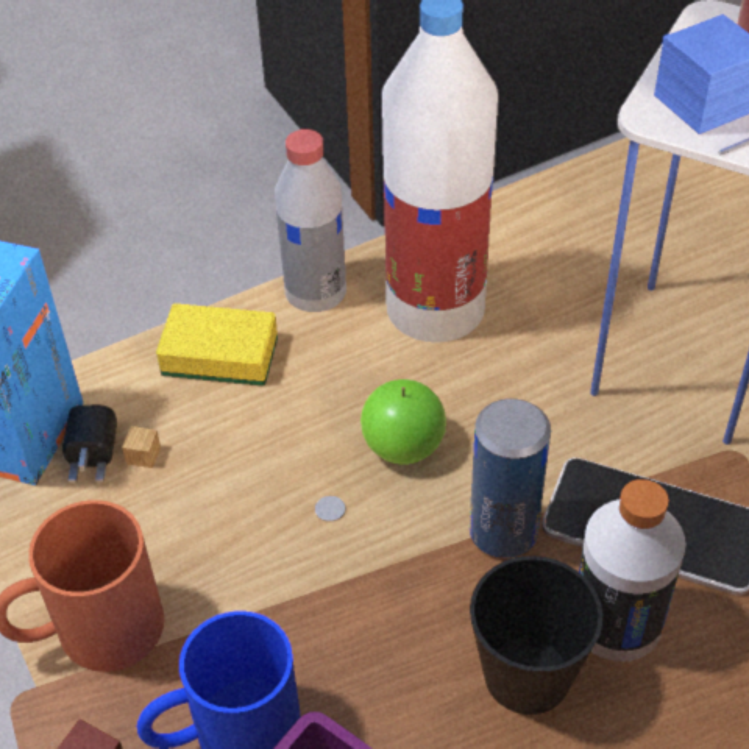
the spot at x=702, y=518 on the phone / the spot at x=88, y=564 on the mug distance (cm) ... 46.7
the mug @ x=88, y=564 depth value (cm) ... 98
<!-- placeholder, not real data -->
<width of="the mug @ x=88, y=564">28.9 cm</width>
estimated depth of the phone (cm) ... 101.8
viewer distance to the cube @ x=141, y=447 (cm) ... 106.4
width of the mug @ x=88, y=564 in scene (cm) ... 10.4
